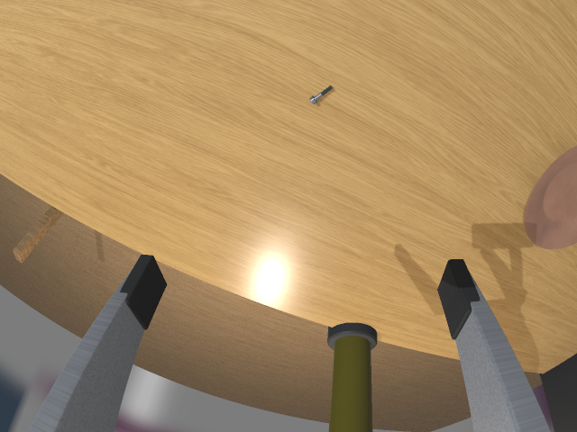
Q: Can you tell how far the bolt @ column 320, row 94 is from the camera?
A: The distance from the camera to the bolt @ column 320, row 94 is 266 mm.
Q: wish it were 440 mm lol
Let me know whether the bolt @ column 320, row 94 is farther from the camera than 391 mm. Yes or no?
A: no
